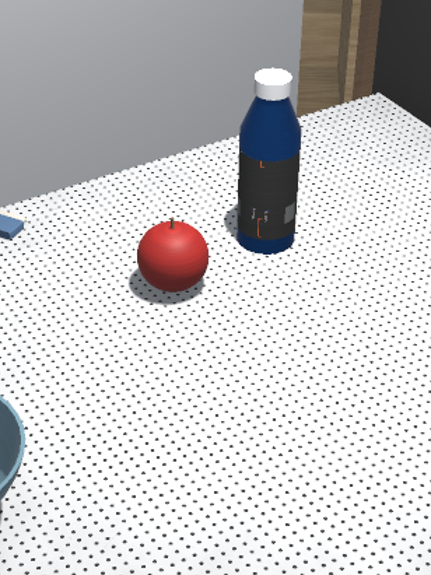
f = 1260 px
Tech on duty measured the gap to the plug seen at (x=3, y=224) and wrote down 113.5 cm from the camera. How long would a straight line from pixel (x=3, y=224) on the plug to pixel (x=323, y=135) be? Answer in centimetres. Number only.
34.7
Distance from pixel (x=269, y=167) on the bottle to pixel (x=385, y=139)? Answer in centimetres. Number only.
25.3
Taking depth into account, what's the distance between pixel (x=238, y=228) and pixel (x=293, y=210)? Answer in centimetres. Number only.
5.2
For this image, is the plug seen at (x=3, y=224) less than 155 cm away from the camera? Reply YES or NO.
YES
